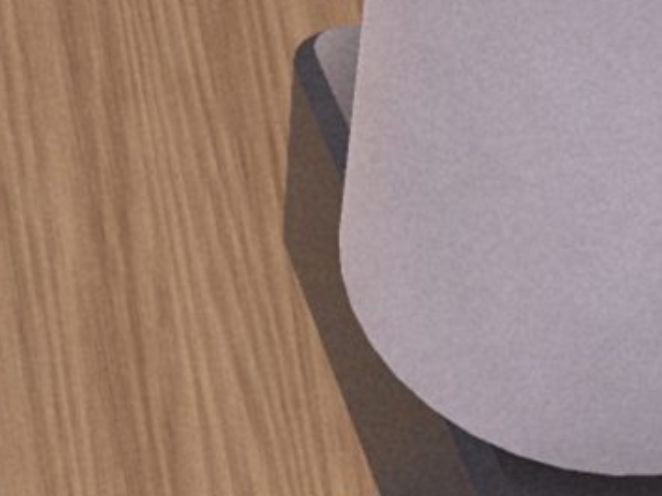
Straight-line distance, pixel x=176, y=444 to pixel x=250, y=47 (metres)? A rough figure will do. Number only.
0.19
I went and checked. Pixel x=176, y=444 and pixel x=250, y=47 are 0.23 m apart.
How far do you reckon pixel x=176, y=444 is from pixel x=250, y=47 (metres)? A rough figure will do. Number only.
0.23
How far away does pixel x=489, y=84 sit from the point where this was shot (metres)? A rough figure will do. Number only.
0.17
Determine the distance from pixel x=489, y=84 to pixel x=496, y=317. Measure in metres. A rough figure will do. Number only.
0.04
